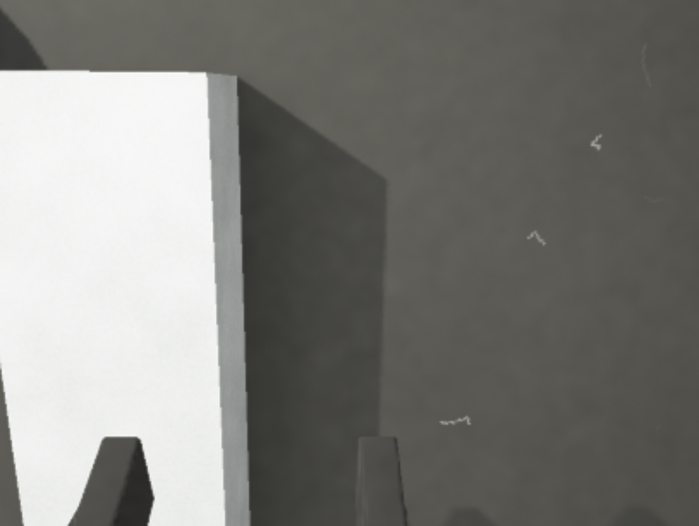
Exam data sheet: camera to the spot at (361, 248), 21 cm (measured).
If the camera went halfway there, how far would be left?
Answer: 10.5 cm
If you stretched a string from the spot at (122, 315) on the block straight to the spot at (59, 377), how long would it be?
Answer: 2.5 cm
